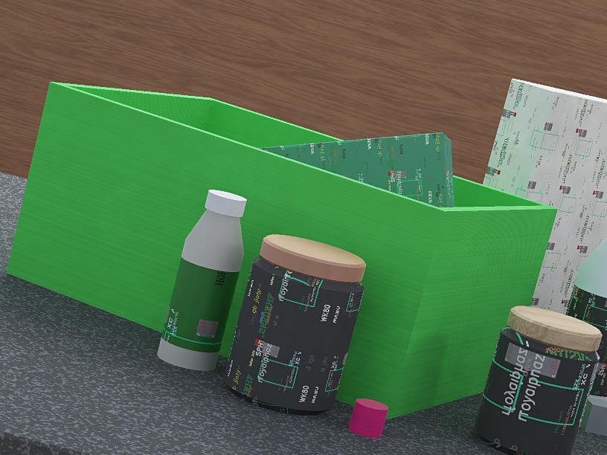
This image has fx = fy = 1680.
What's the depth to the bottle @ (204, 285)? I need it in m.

The z-distance from the camera to the bottle @ (204, 285) is 1.29 m.

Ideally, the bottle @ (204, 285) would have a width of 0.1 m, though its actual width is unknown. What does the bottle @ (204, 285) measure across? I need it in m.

In reality, the bottle @ (204, 285) is 0.05 m wide.

